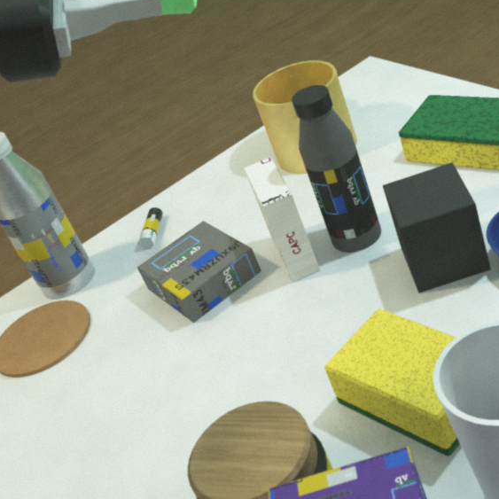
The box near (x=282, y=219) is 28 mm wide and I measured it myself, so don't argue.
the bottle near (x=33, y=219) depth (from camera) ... 802 mm
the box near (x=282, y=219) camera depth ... 738 mm
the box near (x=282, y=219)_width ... 28 mm
